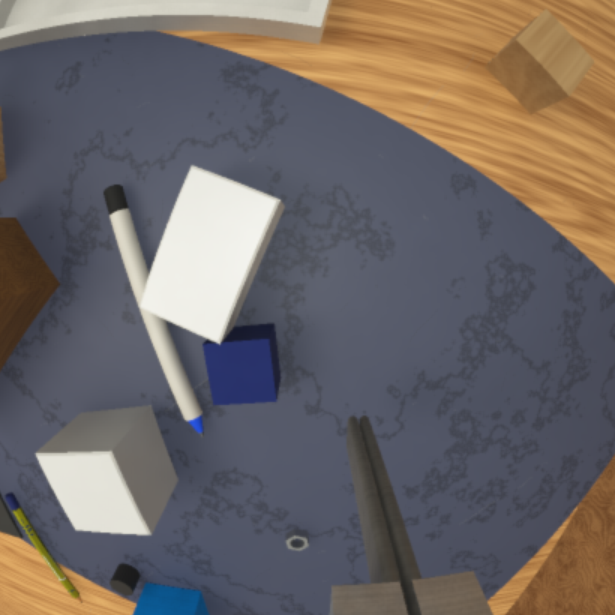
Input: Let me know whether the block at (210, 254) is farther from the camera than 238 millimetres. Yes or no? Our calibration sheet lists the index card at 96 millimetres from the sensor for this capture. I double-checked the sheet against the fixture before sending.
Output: no
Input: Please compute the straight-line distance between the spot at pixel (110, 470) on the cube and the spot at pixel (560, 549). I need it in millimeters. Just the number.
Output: 605
